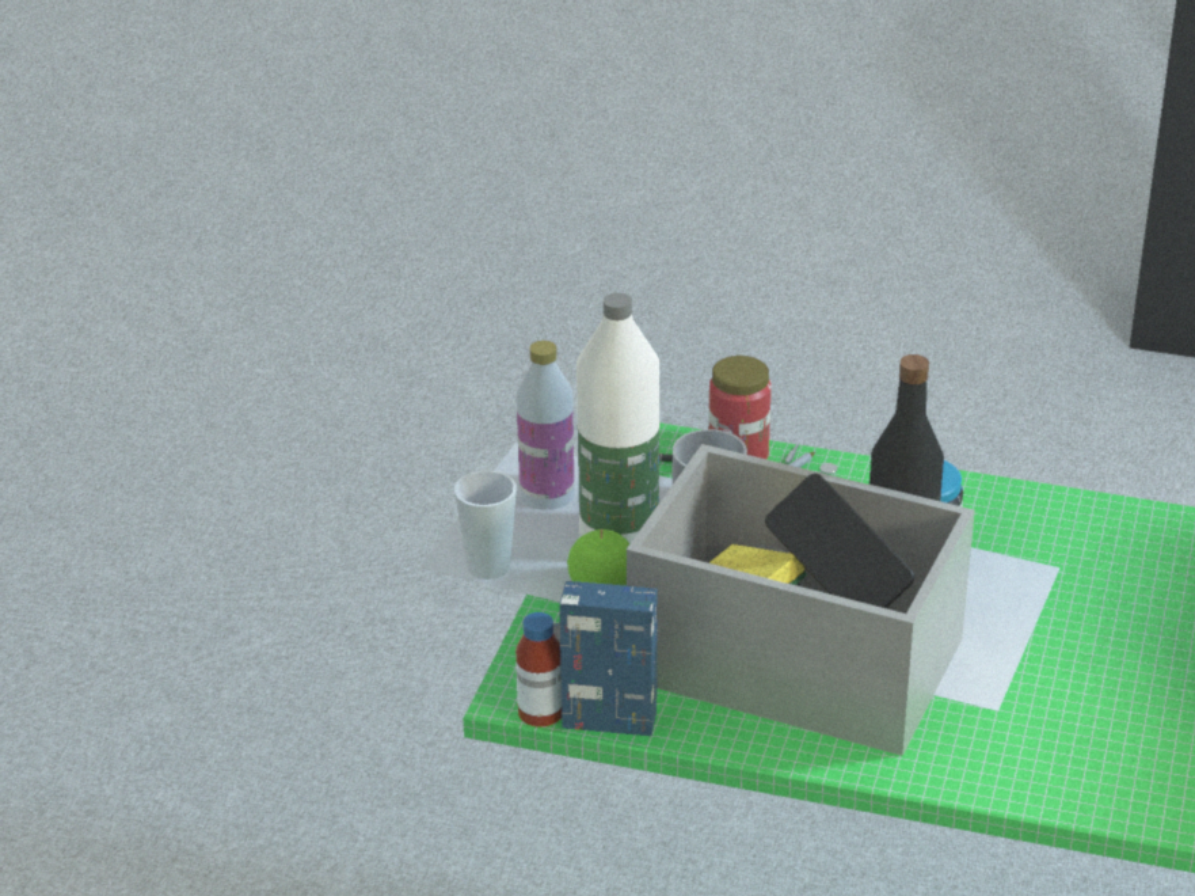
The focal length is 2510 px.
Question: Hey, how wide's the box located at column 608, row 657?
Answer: 0.09 meters

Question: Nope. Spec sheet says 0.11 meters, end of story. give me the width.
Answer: 0.11 meters

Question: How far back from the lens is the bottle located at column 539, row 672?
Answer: 2.91 meters

